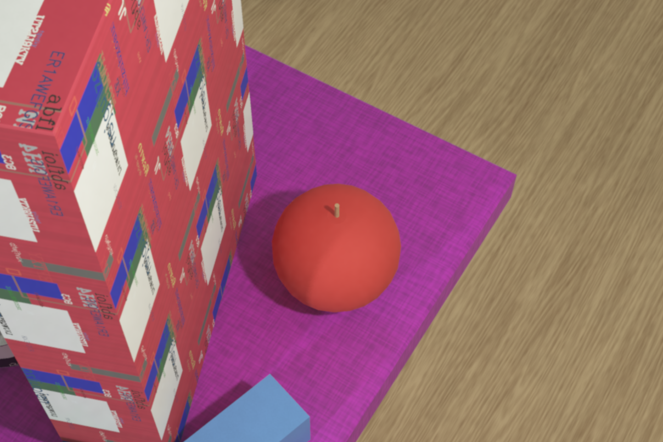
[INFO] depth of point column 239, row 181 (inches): 24.6
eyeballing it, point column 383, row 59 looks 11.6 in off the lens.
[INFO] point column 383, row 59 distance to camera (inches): 74.6
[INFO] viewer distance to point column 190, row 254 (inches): 20.9
